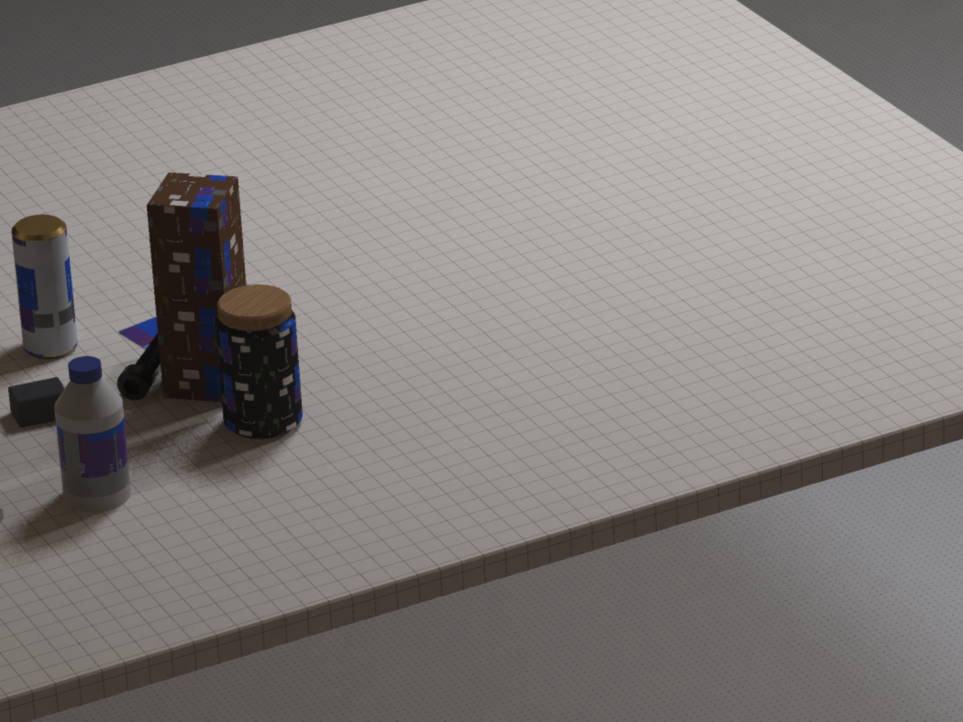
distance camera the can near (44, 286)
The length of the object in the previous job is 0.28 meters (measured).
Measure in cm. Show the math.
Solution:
Actual span ≈ 14.1 cm
Endpoints: (37, 214), (51, 358)
Span in pixels = √((51 - 37)² + (358 - 214)²) = 145 px
Focal length ≈ 4690 px
Depth = focal length × actual span / span in pixels = 4690 × 14.1 / 145 = 456.1 cm
